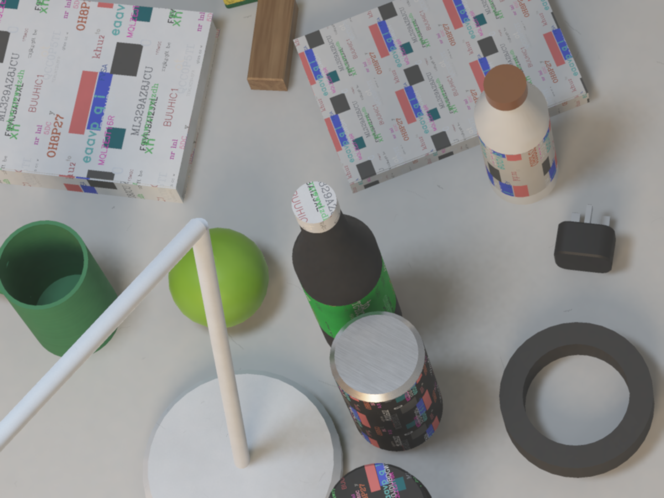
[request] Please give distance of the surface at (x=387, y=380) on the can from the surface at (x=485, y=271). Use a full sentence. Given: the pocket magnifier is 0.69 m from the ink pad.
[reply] A string stretched from the surface at (x=387, y=380) on the can to the surface at (x=485, y=271) would measure 0.18 m.
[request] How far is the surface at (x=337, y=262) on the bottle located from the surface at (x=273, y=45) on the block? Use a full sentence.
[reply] In the real scene, the surface at (x=337, y=262) on the bottle and the surface at (x=273, y=45) on the block are separated by 0.29 m, point to point.
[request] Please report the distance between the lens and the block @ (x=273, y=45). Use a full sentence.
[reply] The depth at the block @ (x=273, y=45) is 2.02 m.
